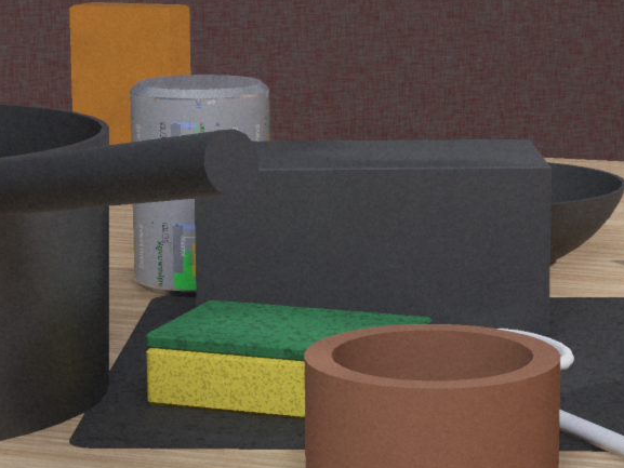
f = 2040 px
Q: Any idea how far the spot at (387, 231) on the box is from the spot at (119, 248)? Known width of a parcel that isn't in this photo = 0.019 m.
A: ~0.276 m
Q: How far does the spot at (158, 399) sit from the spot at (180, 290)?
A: About 0.207 m, straight-line.
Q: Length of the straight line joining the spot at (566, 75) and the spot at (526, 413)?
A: My estimate is 4.3 m.
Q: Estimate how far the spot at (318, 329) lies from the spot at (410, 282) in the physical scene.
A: Just about 0.116 m.
